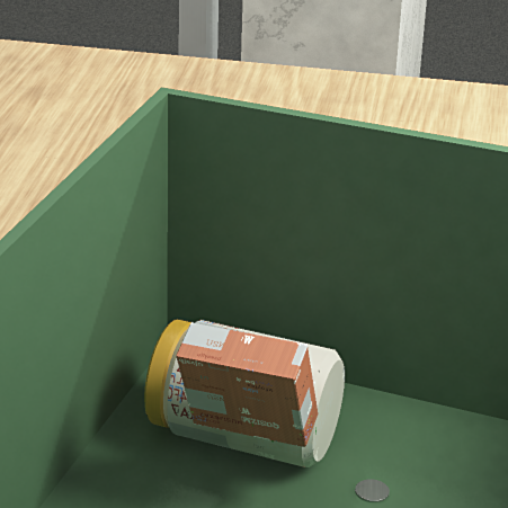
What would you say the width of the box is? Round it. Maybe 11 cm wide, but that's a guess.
about 9 cm
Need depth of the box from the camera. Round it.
about 98 cm
